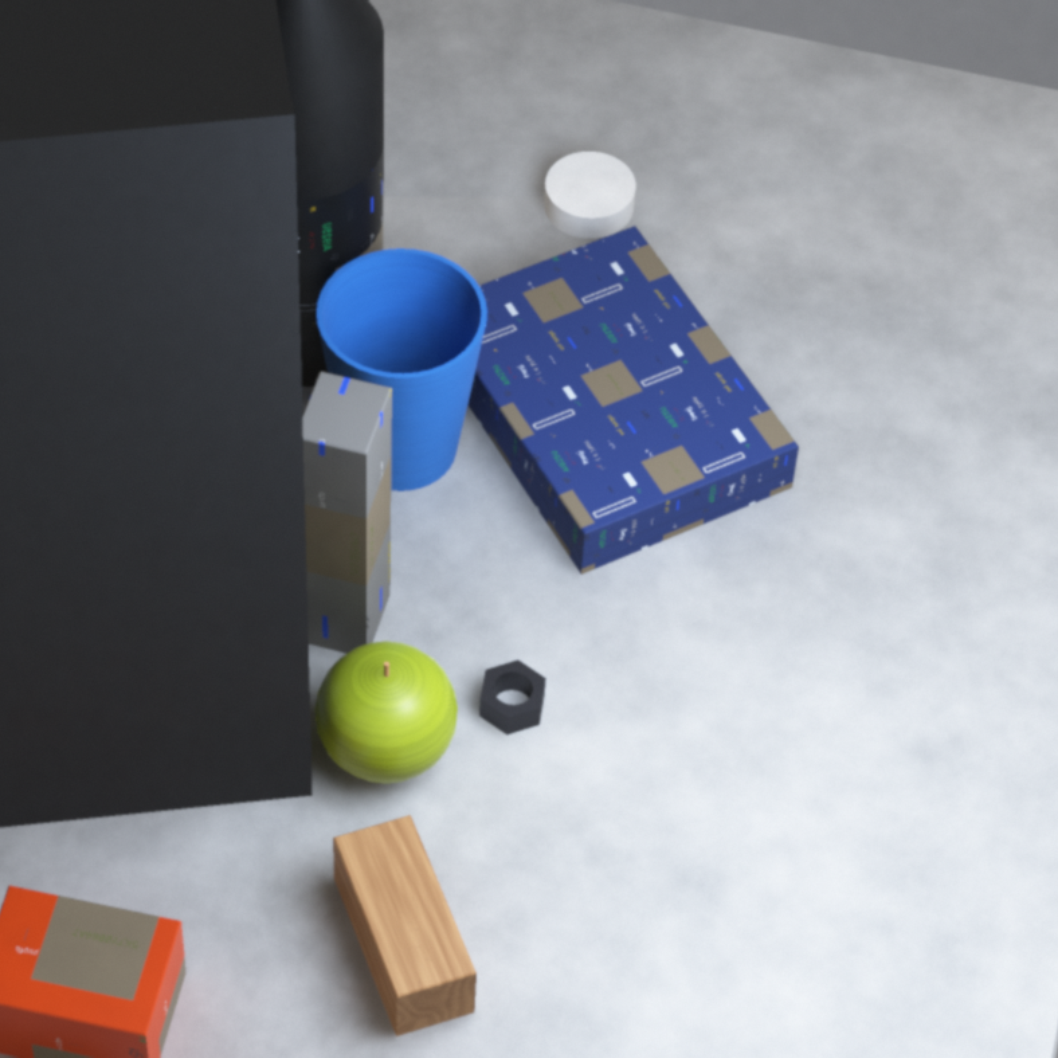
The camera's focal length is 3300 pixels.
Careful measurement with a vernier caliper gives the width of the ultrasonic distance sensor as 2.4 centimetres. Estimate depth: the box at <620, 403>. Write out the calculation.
Real size ≈ 14.0 cm
Edge pixels: (511, 469), (715, 333)
Size in the image = √((715 − 511)² + (469 − 333)²) = 245 px
Depth = focal length × real size ÷ size in the image = 3300 × 14.0 ÷ 245 = 188.6 cm
